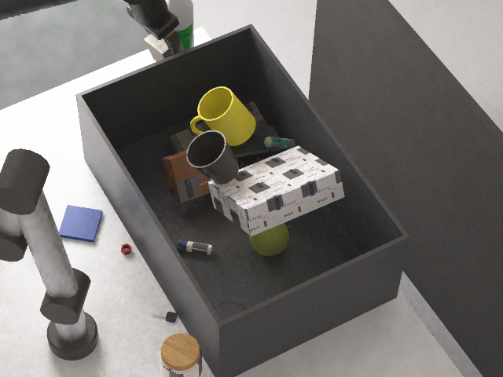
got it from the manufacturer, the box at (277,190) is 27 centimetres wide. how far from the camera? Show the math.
Physical size = 27.0 cm (your figure)
Endpoints: (221, 212), (333, 167)
Apparent size = √((333 − 221)² + (212 − 167)²) = 121 px
Focal length ≈ 1330 px
Depth = focal length × physical size / apparent size = 1330 × 27.0 / 121 = 296.8 cm
